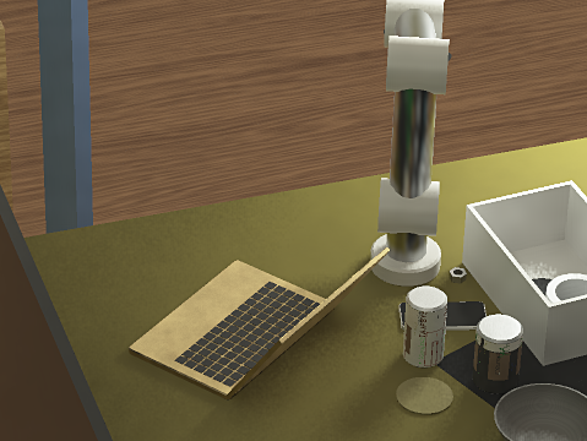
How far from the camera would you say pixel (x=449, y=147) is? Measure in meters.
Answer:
Approximately 6.5 metres.
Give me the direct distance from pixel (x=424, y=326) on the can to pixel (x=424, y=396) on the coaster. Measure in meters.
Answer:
Approximately 0.1 metres.
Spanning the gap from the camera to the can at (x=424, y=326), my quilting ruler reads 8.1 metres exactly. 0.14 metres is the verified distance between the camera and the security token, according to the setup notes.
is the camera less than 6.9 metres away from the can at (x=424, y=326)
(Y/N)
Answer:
N.
